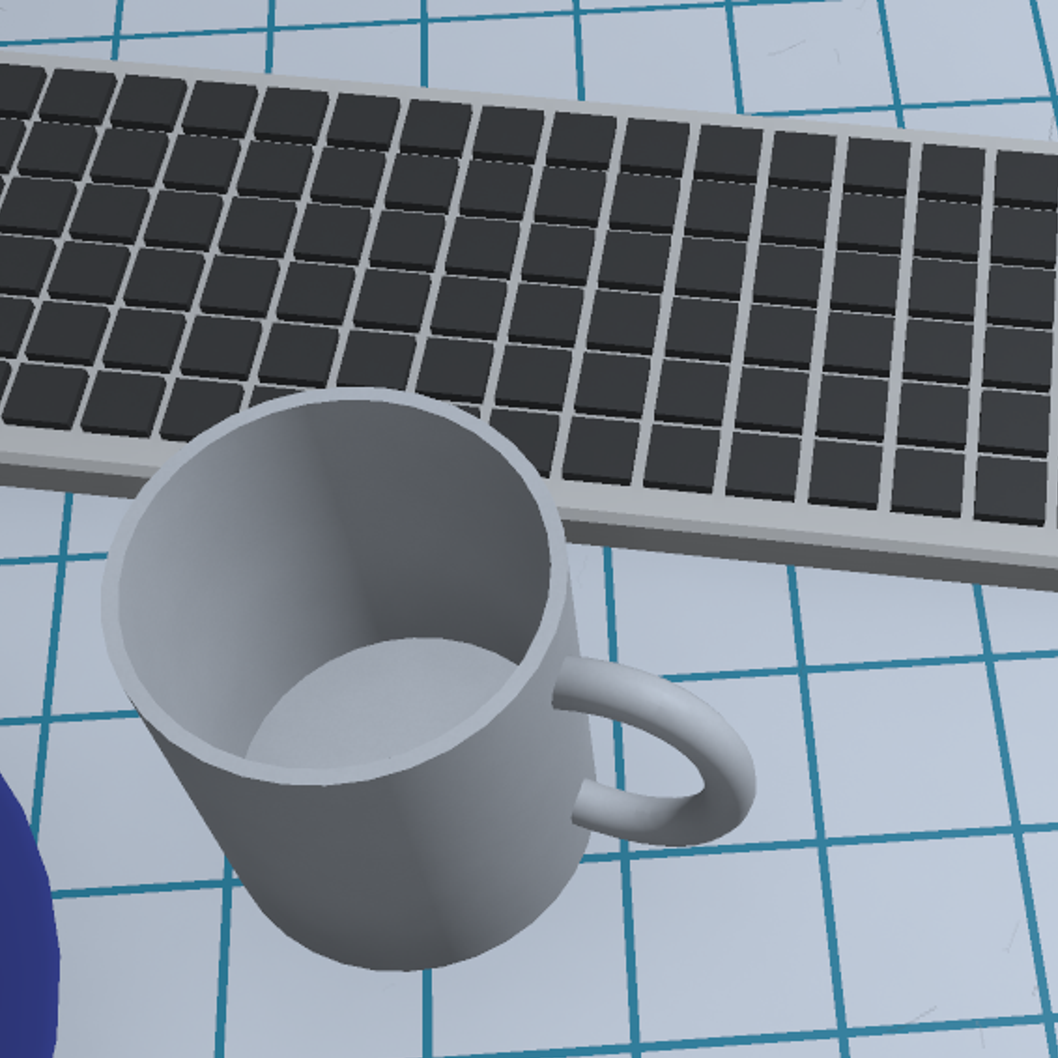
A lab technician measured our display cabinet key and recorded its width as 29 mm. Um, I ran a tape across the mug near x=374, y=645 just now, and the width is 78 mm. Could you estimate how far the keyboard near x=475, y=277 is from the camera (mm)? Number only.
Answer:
448
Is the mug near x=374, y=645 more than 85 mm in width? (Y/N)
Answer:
N
